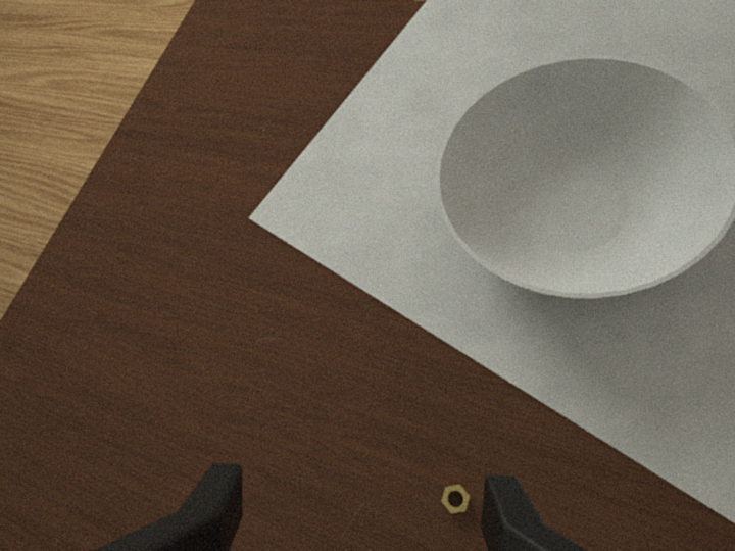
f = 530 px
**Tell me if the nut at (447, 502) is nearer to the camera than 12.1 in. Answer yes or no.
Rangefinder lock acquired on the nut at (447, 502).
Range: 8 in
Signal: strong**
yes

